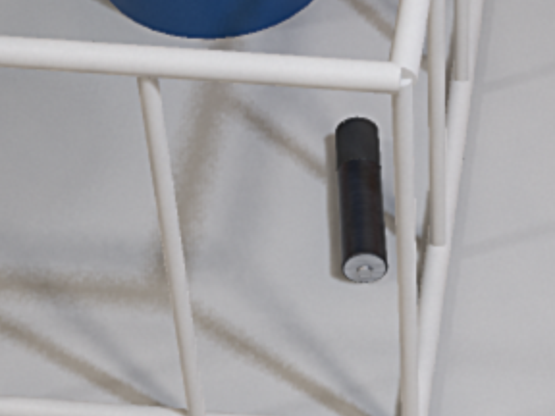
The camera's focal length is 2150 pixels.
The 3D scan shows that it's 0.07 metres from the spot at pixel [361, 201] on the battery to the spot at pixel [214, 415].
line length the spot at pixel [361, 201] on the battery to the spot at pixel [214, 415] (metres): 0.07
